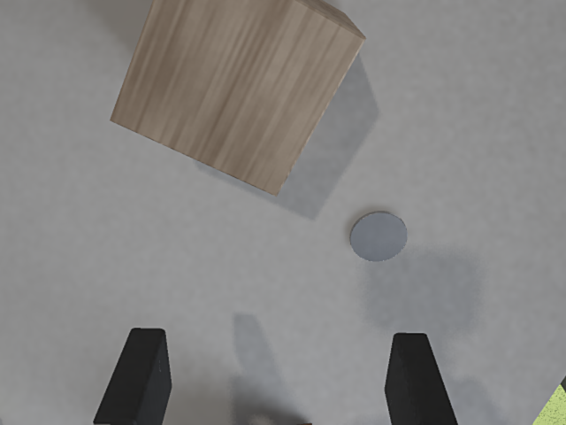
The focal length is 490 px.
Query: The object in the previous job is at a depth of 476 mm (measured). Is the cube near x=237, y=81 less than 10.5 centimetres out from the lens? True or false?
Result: false
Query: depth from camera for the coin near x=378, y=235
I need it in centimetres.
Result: 20.2 centimetres
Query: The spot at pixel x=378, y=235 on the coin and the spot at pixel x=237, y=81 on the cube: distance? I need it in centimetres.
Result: 10.2 centimetres
